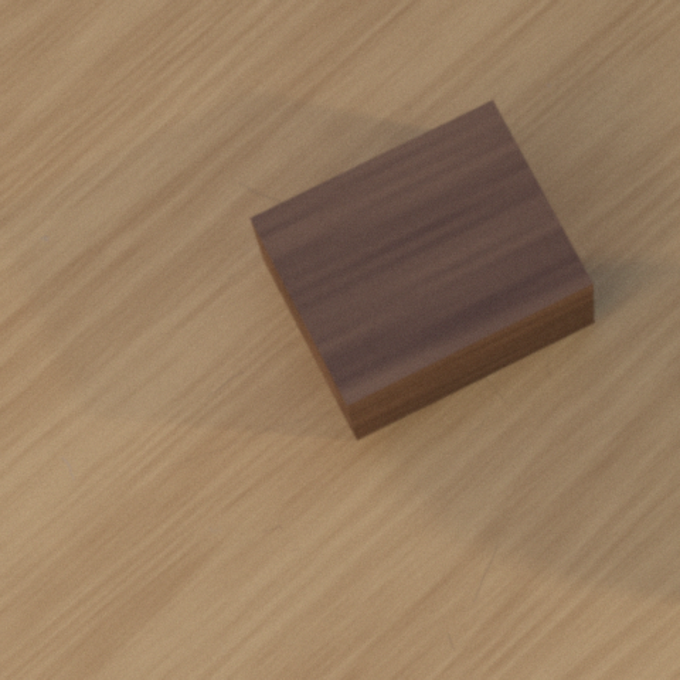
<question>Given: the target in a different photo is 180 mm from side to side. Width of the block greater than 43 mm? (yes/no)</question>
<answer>Yes.</answer>
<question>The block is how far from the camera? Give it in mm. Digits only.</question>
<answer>773</answer>
